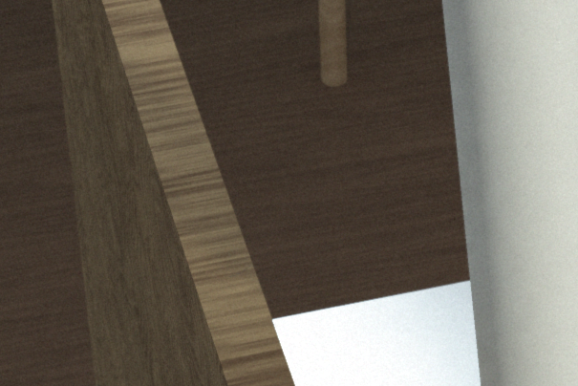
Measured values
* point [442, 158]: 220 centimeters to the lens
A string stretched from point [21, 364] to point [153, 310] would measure 126.9 centimeters.
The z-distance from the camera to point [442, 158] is 220 centimeters.
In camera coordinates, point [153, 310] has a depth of 78.4 centimeters.
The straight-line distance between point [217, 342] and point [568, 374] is 9.7 centimeters.
